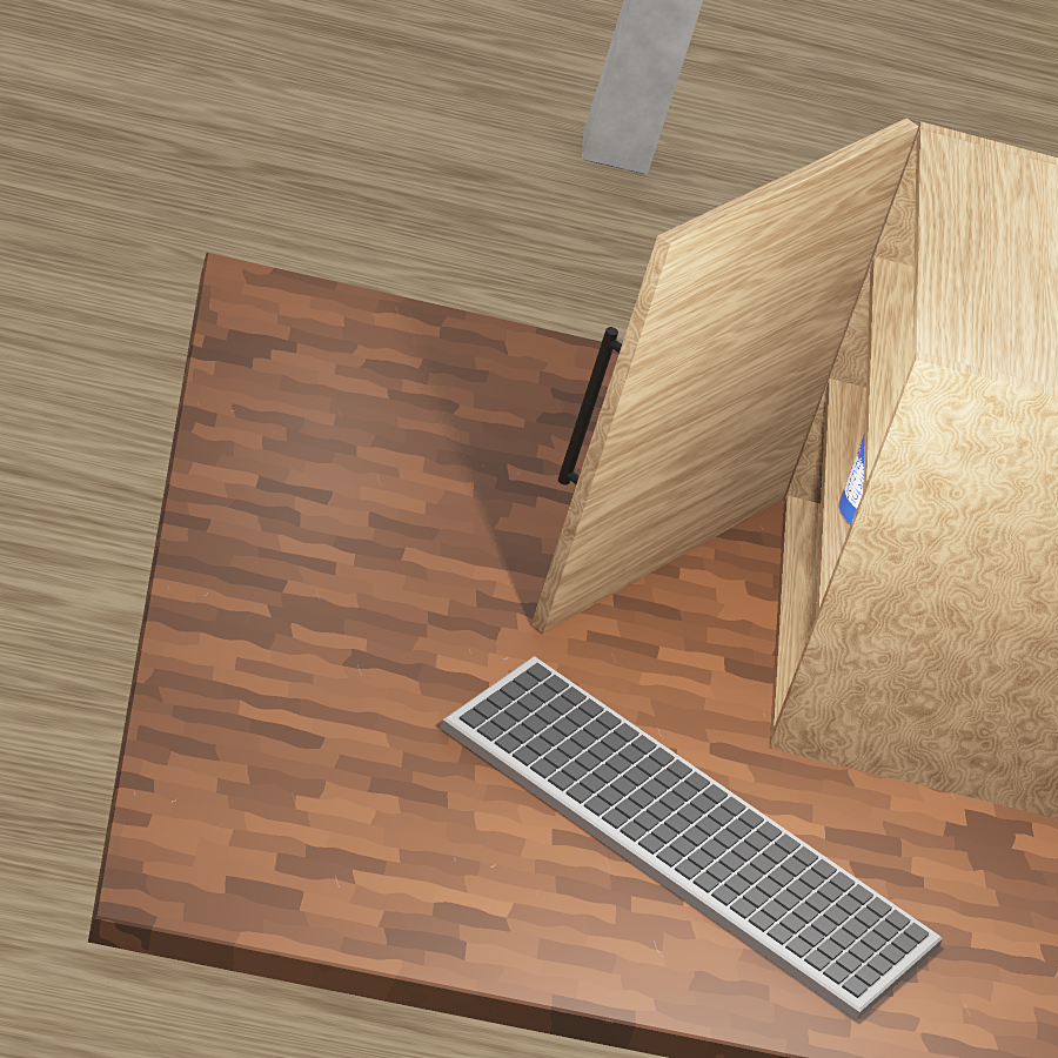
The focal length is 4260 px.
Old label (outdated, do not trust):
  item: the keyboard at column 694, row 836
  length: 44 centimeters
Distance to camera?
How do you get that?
Actual size ≈ 43.3 cm
Edges: (484, 691), (900, 980)
Size in pixels = sqrt((900 - 484)^2 + (980 - 691)^2) = 507 px
Depth = focal length * actual size / size in pixels = 4260 * 43.3 / 507 = 363.8 cm
